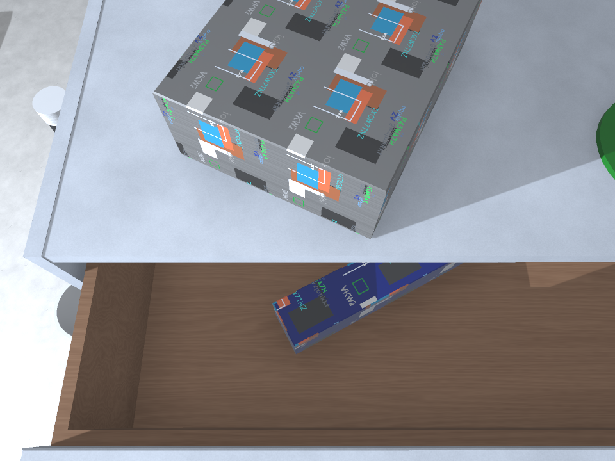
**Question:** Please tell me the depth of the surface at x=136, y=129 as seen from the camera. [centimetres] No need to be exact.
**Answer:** 29 centimeters

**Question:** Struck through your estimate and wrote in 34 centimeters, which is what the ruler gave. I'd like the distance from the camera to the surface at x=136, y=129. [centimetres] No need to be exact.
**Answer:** 34 centimeters

